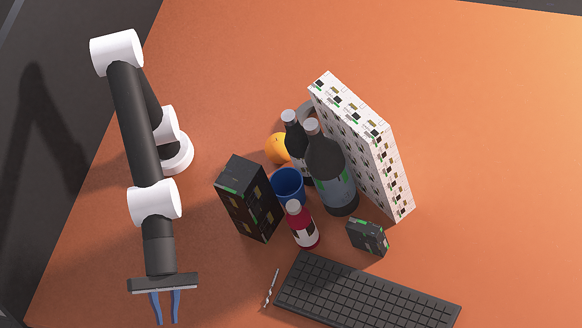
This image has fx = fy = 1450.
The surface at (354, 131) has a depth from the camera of 272 centimeters.
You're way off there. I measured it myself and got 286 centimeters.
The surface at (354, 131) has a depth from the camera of 286 centimeters.
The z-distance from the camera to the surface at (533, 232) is 303 centimeters.
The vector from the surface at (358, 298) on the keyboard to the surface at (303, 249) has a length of 18 centimeters.
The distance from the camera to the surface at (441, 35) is 334 centimeters.
